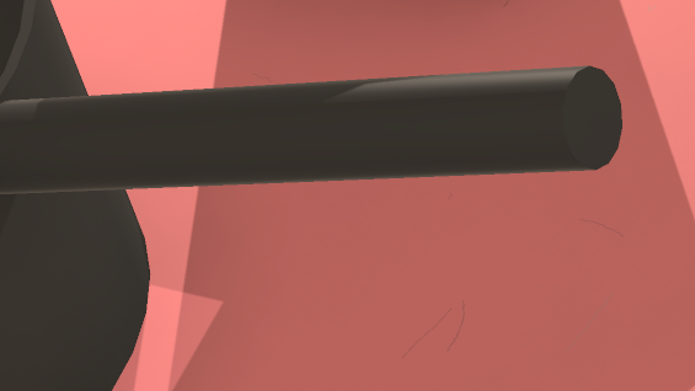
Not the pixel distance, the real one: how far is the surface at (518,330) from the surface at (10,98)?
about 13.5 centimetres
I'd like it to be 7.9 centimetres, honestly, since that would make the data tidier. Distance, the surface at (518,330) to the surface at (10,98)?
about 13.5 centimetres
